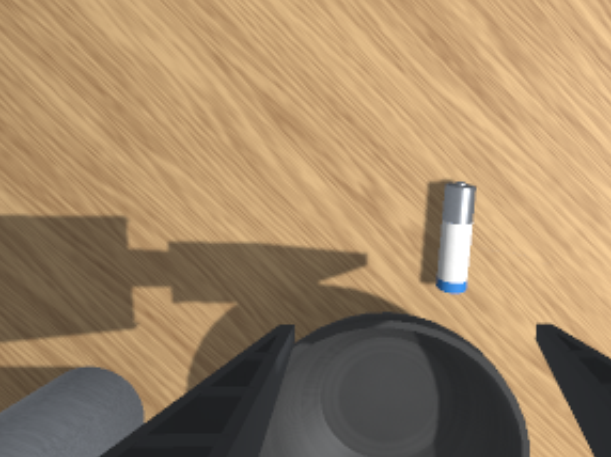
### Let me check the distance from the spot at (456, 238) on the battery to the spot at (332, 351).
0.082 m.

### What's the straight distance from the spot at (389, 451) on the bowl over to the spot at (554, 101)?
0.192 m.

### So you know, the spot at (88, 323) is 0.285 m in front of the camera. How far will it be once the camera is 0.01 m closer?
0.275 m.

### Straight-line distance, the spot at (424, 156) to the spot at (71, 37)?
0.184 m.

